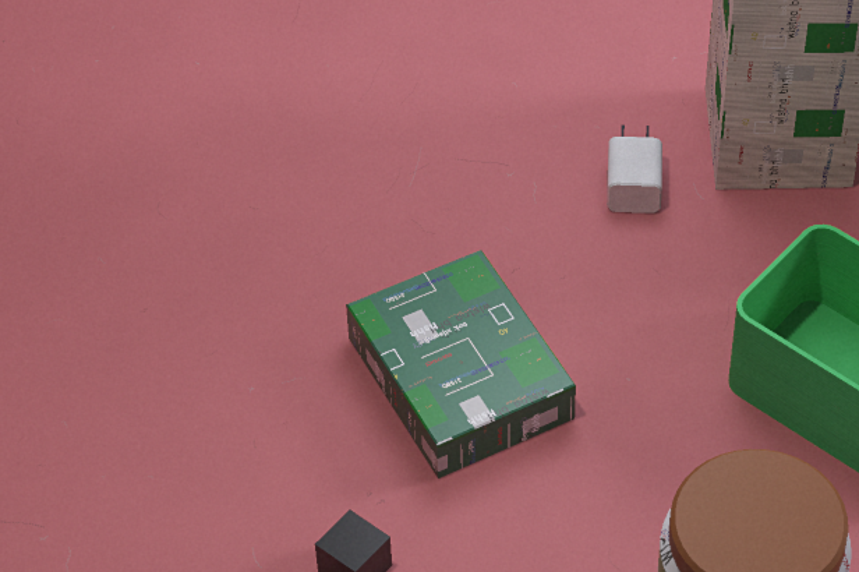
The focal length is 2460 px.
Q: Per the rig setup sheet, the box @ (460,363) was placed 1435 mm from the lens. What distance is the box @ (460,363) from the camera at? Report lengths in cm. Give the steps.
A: Distance from the camera = 143.5 cm, as given
No estimate is needed, so the answer is 143.5 cm.
